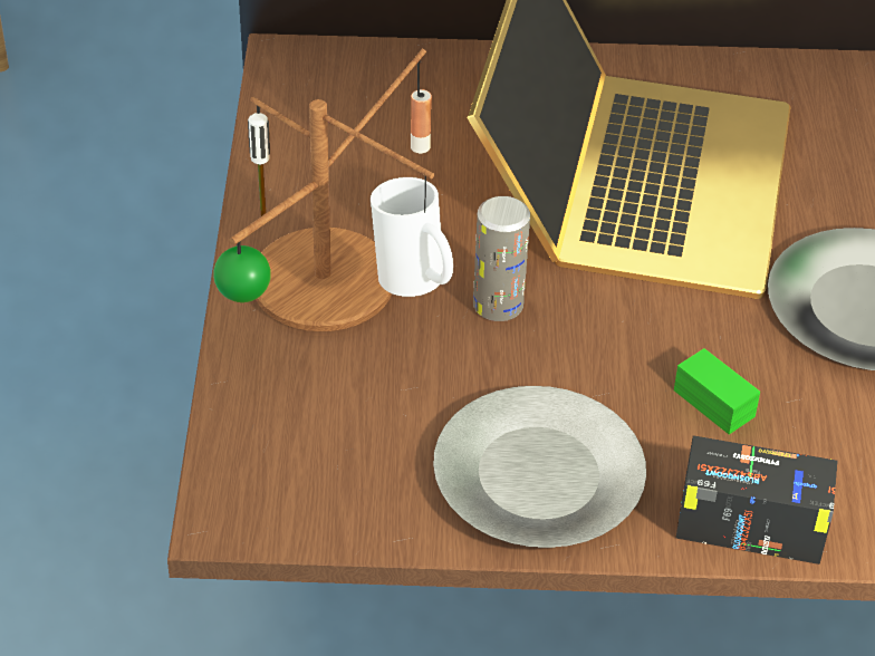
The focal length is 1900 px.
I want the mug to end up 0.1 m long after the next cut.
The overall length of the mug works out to 0.12 m.
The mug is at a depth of 1.83 m.
